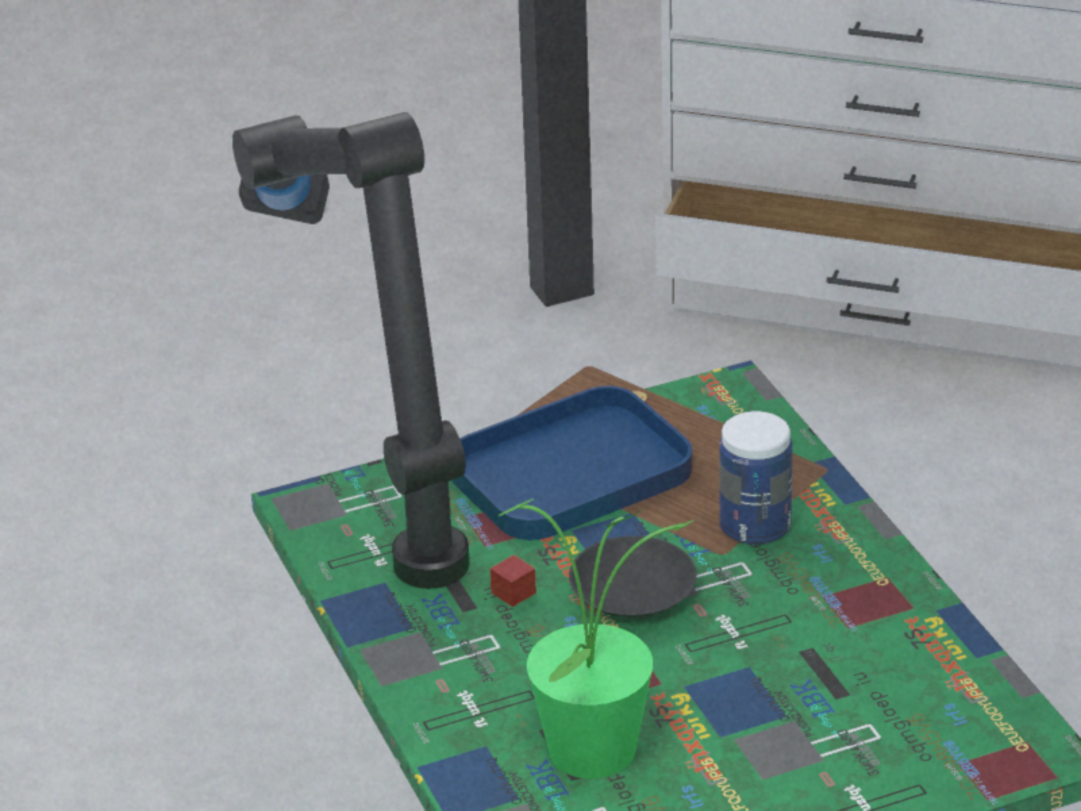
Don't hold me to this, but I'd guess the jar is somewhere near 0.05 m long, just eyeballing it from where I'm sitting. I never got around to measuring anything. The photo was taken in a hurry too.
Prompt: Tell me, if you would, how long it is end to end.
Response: 0.15 m

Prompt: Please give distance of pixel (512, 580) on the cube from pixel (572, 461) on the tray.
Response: 0.28 m

